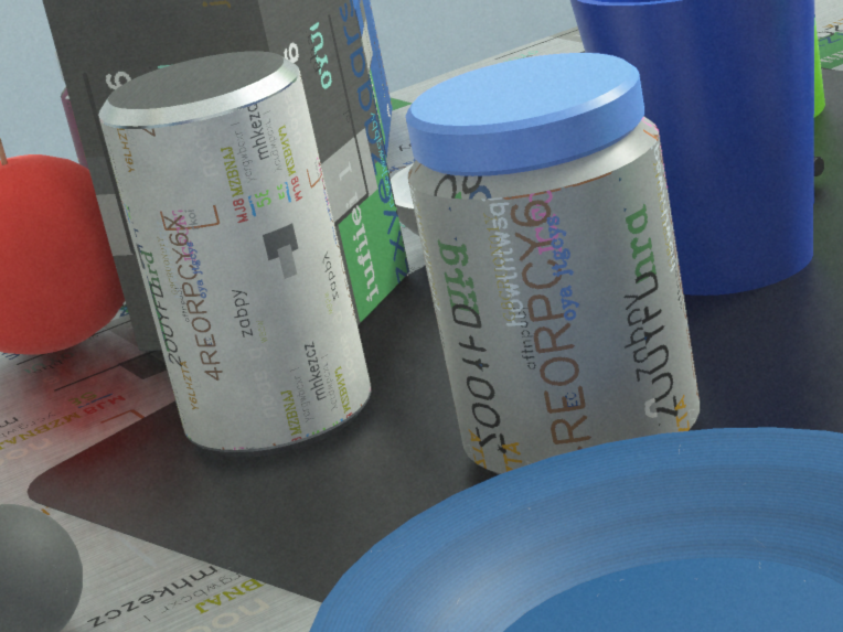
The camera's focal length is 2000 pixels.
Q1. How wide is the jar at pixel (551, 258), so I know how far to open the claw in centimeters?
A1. I'd put it at 7 cm.

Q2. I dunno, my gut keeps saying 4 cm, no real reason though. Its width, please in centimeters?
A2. It's about 7 cm across.

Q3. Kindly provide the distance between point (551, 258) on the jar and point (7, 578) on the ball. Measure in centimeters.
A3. My estimate is 18 cm.

